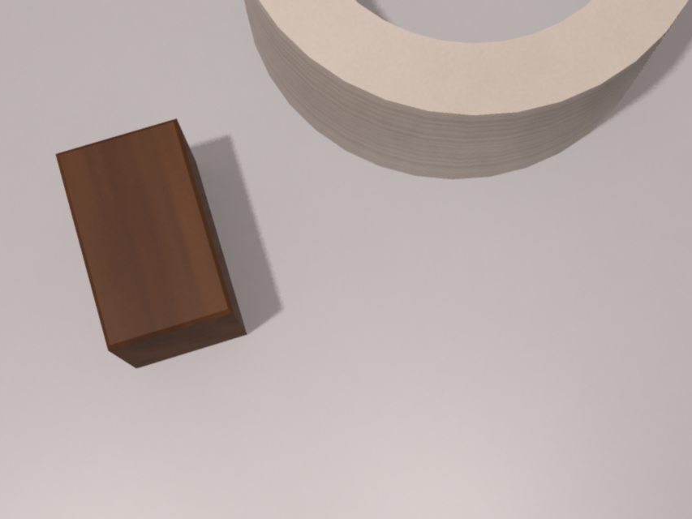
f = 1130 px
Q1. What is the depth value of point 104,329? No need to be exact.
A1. 24 centimeters

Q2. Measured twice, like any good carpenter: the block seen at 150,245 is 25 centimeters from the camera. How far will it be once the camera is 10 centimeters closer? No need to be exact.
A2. 15 centimeters

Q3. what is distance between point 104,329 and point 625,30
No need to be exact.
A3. 13 centimeters

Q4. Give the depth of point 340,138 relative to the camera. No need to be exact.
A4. 28 centimeters

